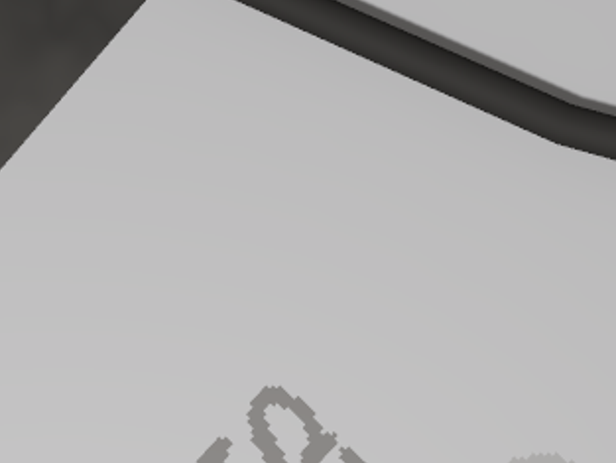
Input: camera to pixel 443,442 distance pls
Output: Approximately 0.133 metres.
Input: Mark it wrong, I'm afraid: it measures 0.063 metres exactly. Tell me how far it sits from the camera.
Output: 0.063 metres.
